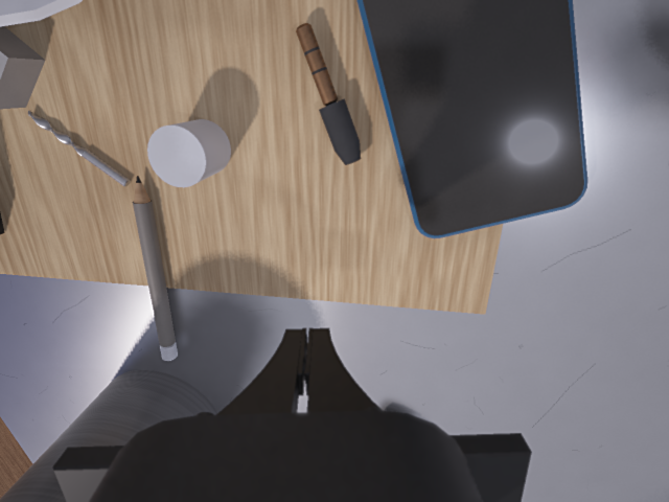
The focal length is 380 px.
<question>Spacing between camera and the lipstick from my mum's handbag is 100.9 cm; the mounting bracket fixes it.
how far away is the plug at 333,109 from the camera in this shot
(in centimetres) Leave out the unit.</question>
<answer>15.1</answer>
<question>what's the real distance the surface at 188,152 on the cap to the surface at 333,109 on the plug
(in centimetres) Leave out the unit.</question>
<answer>6</answer>
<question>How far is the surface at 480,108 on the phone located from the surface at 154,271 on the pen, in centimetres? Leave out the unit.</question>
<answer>17.1</answer>
